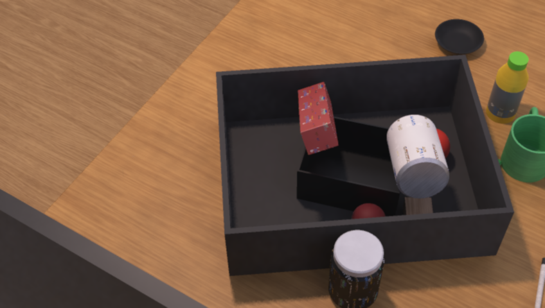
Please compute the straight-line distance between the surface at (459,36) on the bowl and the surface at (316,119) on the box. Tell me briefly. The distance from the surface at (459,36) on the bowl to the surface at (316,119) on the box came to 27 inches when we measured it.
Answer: 27 inches, as you mentioned.
